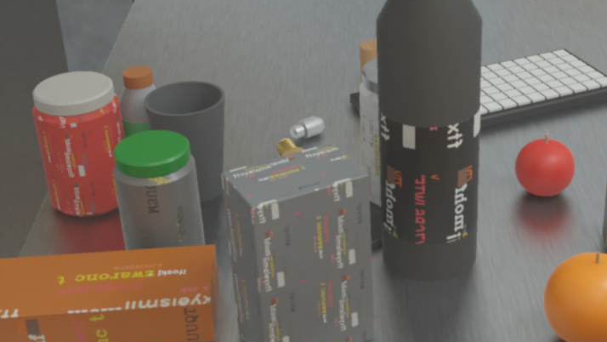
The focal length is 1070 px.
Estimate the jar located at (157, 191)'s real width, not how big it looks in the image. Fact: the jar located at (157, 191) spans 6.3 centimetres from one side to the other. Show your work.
True size ≈ 6.3 cm (from the question)
So the width is 6.3 cm.
